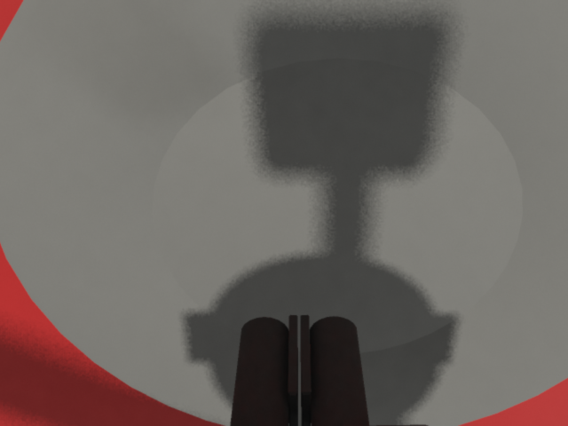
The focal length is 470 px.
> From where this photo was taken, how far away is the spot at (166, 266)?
Estimated at 173 mm.
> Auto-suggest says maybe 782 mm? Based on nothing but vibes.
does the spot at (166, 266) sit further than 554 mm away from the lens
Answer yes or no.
No
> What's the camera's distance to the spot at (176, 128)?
140 mm.
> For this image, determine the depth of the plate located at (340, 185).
It's about 148 mm away.
